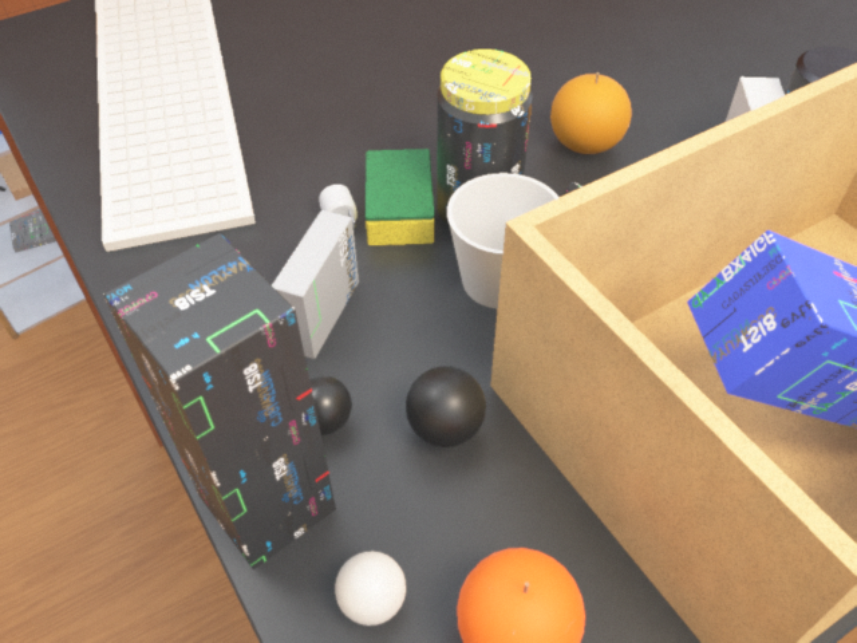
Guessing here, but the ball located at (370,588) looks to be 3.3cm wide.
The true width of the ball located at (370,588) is 4.1cm.
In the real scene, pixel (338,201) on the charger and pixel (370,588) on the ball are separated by 34.7cm, point to point.
